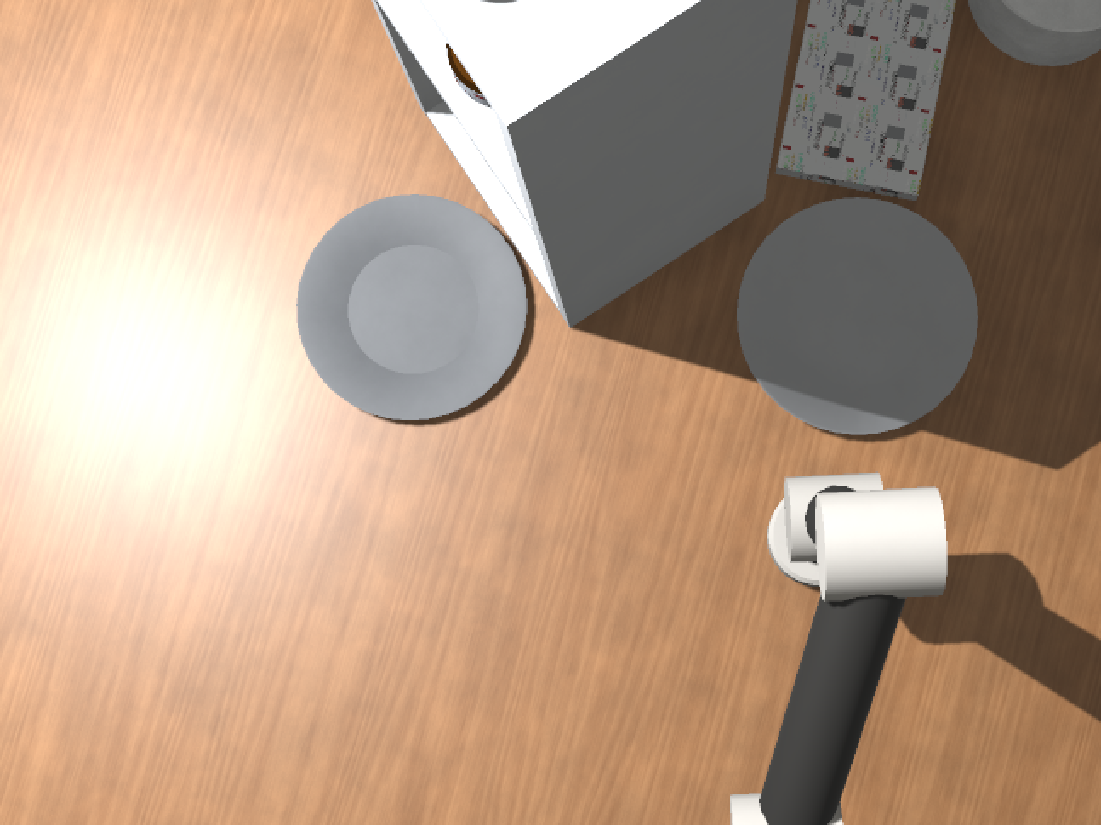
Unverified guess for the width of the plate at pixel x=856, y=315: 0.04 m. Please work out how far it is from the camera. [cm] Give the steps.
Actual size ≈ 23.3 cm
Edge pixels: (772, 231), (942, 400)
Size in the image = √((942 − 772)² + (400 − 231)²) = 240 px
Focal length ≈ 1740 px
Depth = focal length × actual size / size in the image = 1740 × 23.3 / 240 = 168.9 cm
